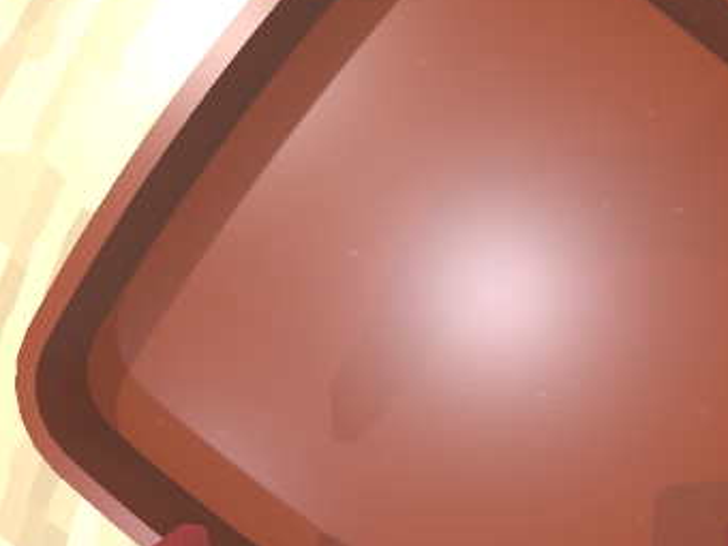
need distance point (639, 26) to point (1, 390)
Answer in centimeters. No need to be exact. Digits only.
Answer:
22
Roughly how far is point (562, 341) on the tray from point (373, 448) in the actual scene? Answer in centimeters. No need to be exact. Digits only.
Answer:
6
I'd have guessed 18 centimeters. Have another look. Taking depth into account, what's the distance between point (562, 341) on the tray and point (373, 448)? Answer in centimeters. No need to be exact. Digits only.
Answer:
6
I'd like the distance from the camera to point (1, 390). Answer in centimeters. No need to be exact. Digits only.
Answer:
20
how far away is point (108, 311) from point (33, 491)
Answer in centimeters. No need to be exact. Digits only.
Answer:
7
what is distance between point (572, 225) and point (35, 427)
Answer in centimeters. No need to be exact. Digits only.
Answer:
15
